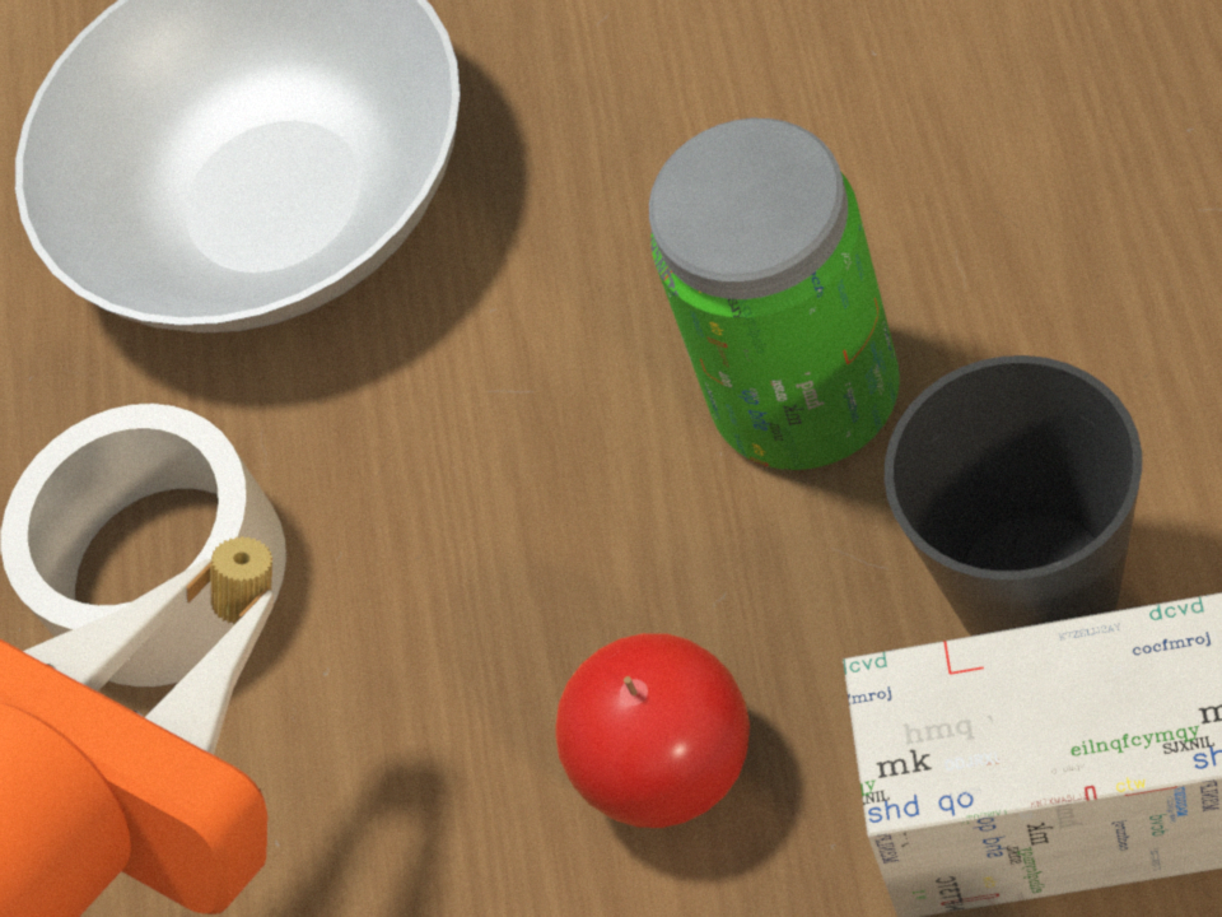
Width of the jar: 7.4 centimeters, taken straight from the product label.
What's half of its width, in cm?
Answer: 3.7 centimeters
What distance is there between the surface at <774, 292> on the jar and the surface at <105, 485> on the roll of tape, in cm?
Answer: 30.9 centimeters
